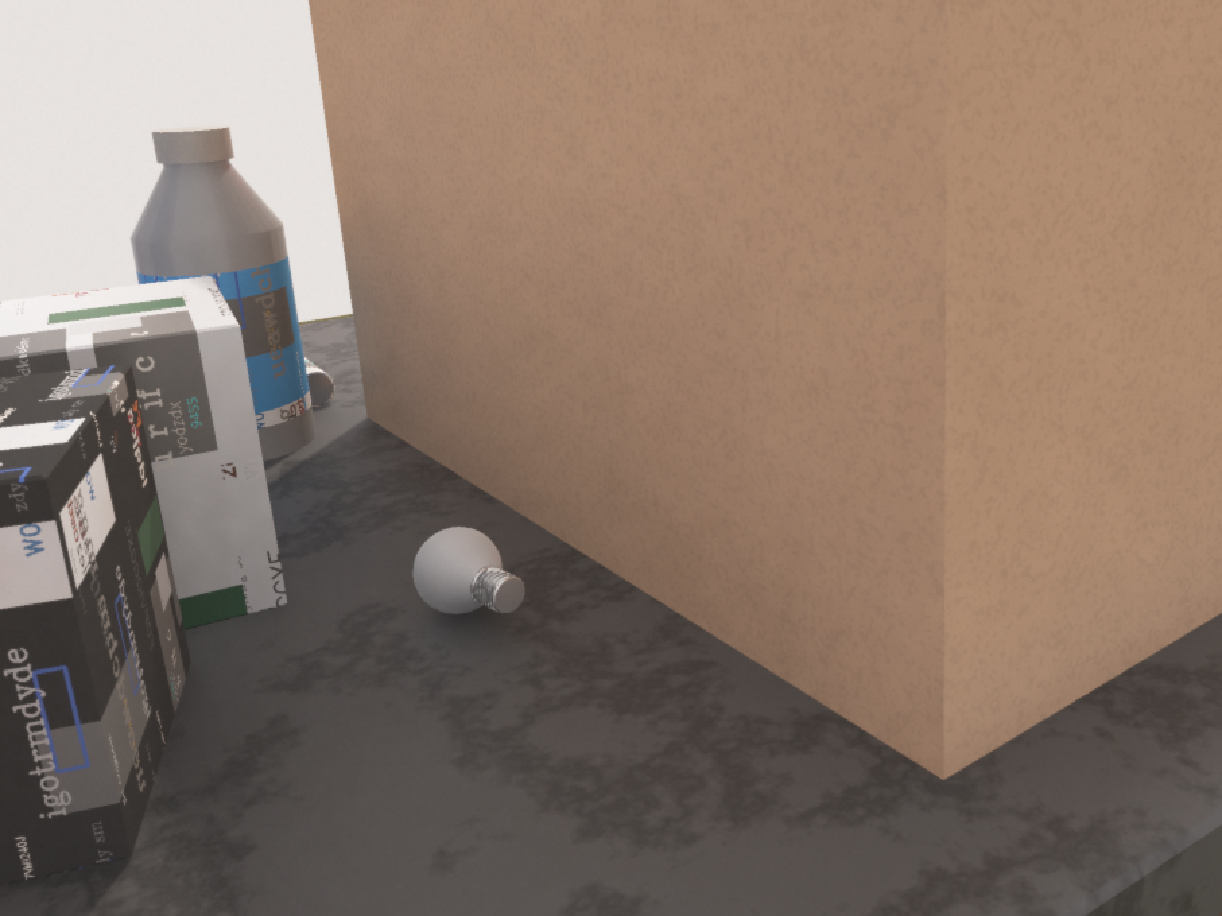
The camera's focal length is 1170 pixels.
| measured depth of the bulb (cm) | 36 |
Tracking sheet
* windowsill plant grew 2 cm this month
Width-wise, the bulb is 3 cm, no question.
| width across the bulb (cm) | 3 |
